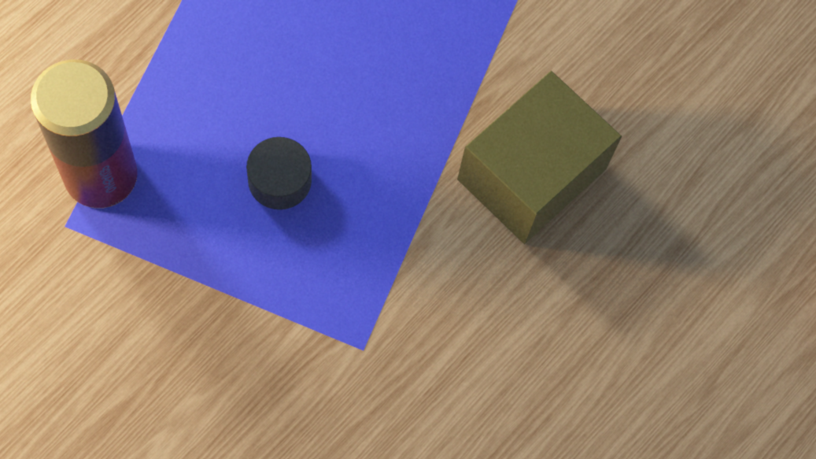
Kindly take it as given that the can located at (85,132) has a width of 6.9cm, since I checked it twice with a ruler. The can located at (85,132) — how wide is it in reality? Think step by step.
Physical size = 6.9 cm (given)
There's nothing to calculate: the width is 6.9 cm.
